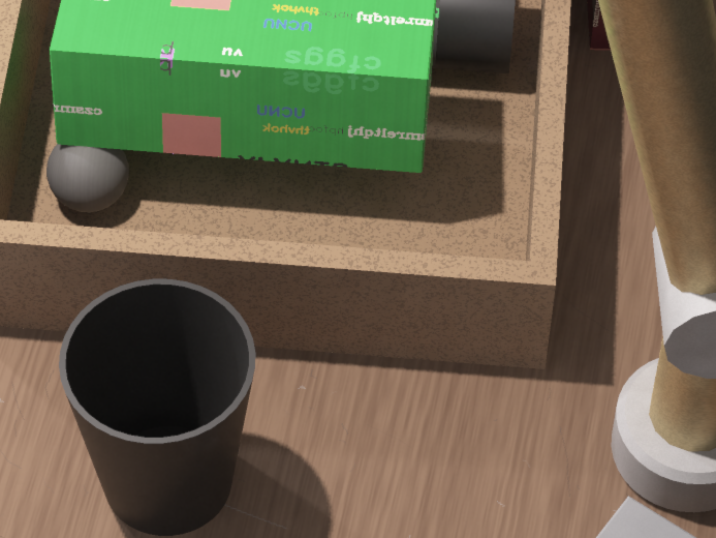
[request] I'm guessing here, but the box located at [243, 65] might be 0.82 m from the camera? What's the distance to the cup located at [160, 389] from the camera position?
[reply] 1.33 m
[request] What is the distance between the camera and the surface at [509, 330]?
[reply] 1.36 m
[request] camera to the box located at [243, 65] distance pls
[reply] 1.35 m
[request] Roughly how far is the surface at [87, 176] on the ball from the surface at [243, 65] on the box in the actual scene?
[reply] 0.11 m
